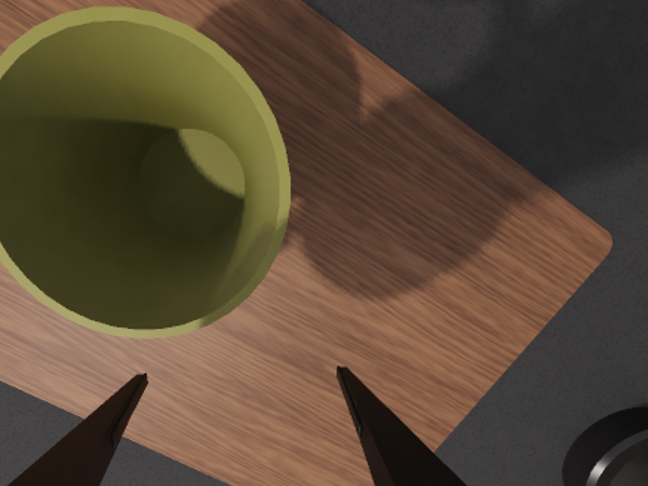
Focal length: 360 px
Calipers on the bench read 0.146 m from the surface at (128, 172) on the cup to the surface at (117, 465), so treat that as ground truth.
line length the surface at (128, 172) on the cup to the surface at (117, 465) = 0.146 m
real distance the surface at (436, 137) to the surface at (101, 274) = 0.132 m
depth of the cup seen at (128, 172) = 0.125 m
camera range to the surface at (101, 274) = 0.089 m
